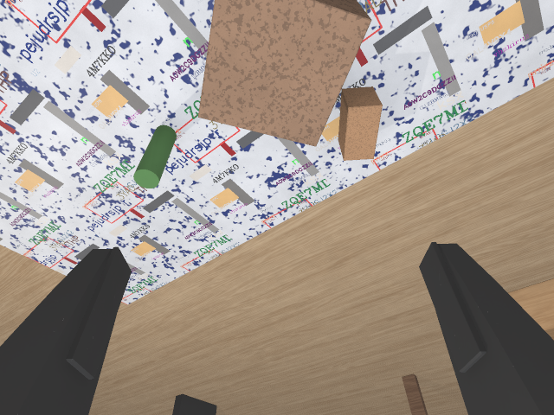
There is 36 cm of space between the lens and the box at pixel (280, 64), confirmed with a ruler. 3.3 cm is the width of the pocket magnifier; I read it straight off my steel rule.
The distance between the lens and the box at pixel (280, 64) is 36 cm.
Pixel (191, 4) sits 40.1 cm from the camera.
